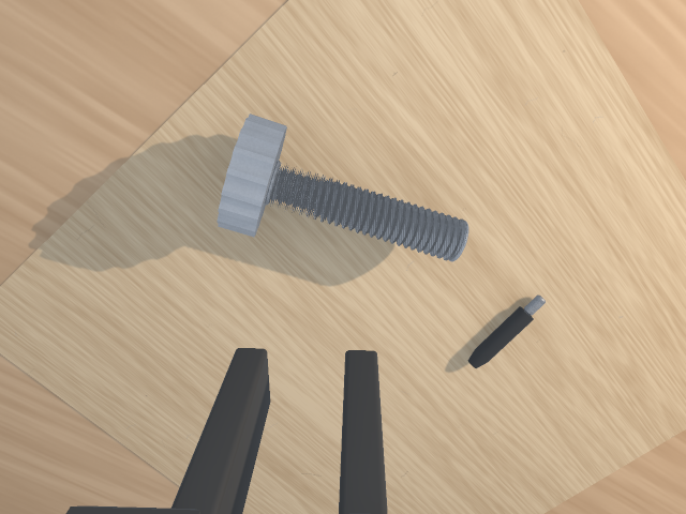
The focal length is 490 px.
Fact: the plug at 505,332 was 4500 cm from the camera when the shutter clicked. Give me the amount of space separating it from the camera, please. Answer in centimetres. About 25.3 cm, going by the photo. Is 4500 cm a typo?
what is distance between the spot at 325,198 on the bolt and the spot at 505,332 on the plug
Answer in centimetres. approx. 12.3 cm
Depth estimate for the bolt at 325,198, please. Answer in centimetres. approx. 20 cm
